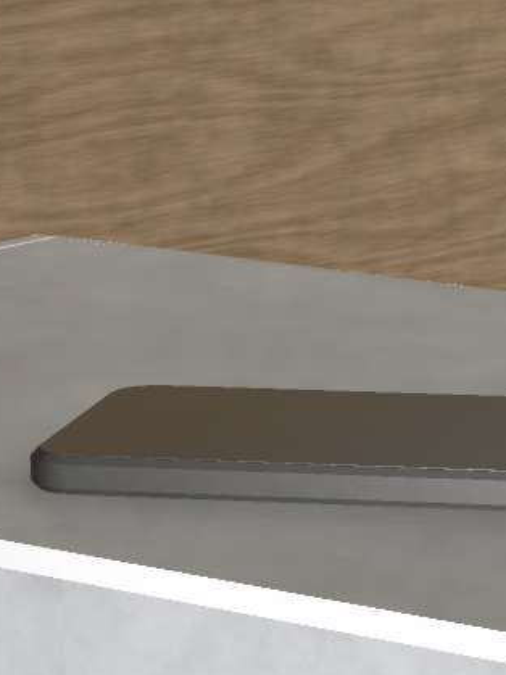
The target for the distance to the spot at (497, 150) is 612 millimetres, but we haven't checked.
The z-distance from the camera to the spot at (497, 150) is 5812 millimetres.
